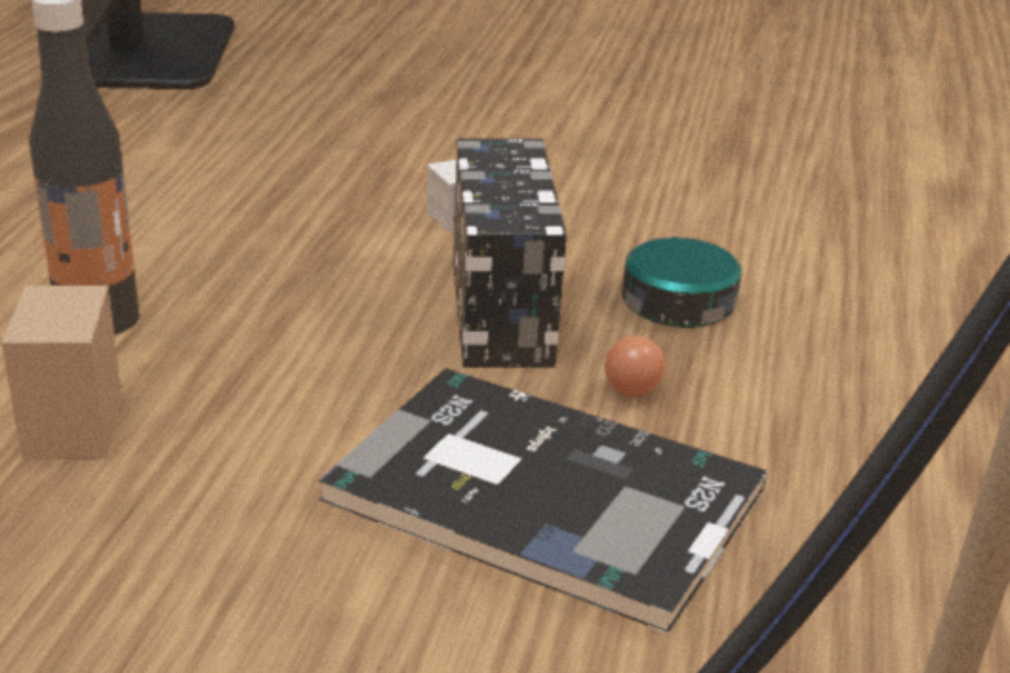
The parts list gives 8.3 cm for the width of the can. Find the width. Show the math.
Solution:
True size ≈ 8.3 cm (from the question)
Answer: 8.3 cm
